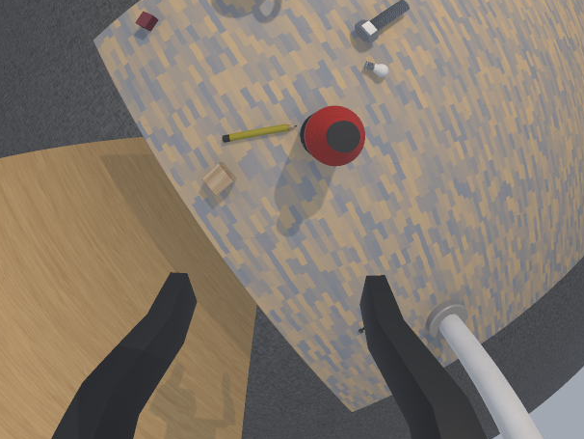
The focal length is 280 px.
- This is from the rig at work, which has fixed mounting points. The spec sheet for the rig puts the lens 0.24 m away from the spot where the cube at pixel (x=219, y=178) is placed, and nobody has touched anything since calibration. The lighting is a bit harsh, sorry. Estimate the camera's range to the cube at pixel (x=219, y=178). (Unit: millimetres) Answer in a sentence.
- No need to estimate: it's 240 mm.
